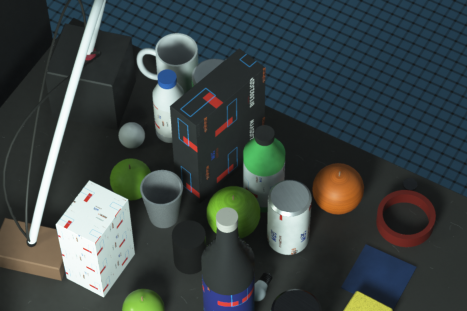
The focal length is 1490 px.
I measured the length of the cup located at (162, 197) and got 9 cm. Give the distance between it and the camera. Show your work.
Actual size ≈ 9.0 cm, as given
Edges: (161, 170), (161, 227)
Size in pixels = 227 - 170 = 57 px
Depth = focal length * actual size / size in pixels = 1490 * 9.0 / 57 = 235.3 cm
